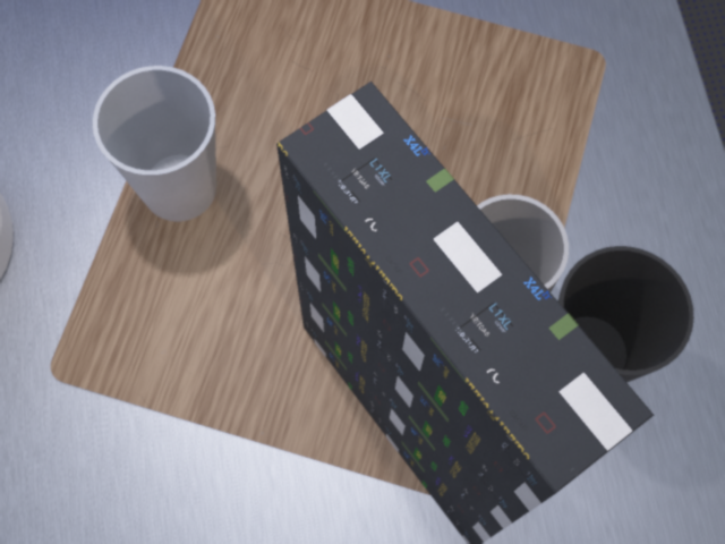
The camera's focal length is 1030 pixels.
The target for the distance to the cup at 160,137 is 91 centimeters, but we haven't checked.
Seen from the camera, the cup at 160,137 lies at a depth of 76.4 centimeters.
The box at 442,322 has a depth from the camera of 43.9 centimeters.
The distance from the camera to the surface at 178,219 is 77 centimeters.
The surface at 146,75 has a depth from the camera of 69.8 centimeters.
